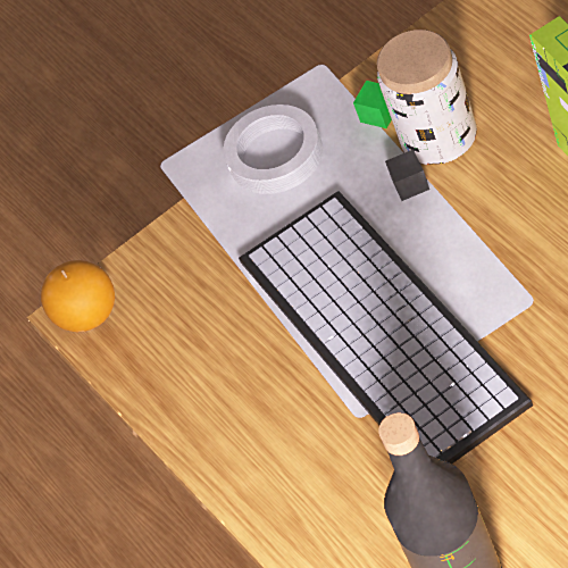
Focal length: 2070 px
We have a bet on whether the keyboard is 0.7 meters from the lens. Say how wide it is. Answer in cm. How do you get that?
Depth ≈ 210.0 cm
Edge pixels: (337, 375), (429, 291)
Size in pixels = √((429 − 337)² + (375 − 291)²) = 125 px
Real size = depth × size in pixels ÷ focal length = 210.0 × 125 ÷ 2070 = 12.7 cm
